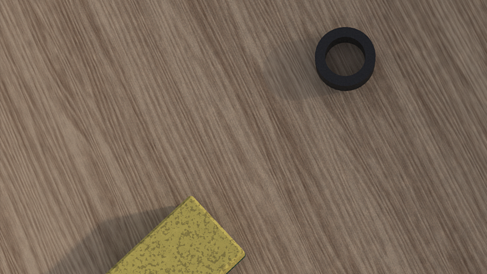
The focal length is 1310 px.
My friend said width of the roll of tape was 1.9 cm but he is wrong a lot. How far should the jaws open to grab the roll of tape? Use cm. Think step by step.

Depth ≈ 103.3 cm
Edge pixels: (315, 58), (375, 58)
Apparent span = 375 - 315 = 60 px
Physical span = depth · apparent span / focal length = 103.3 · 60 / 1310 = 4.7 cm
